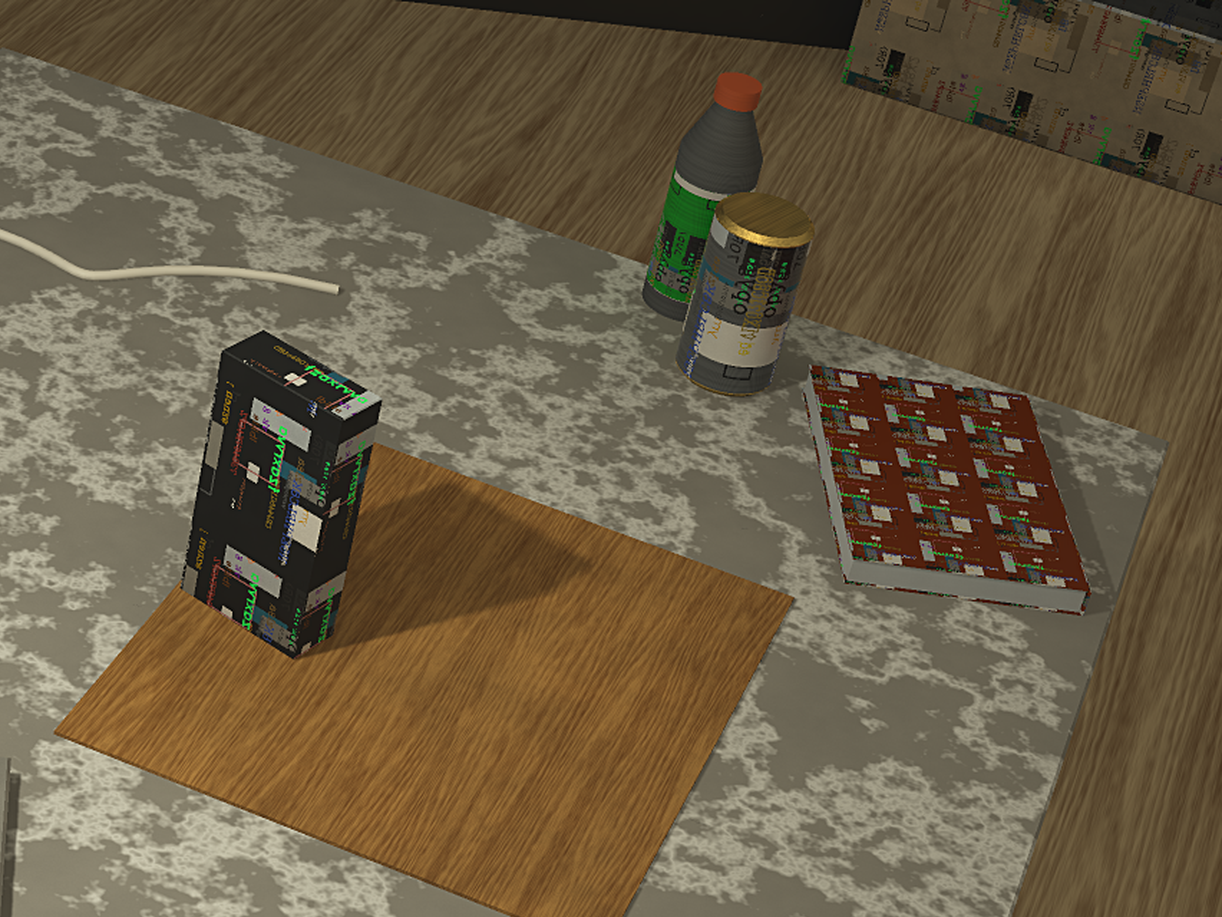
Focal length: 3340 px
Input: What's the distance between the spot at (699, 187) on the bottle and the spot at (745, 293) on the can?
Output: Approx. 0.1 m
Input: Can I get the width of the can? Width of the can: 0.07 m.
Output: 0.07 m
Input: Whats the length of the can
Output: Approx. 0.14 m
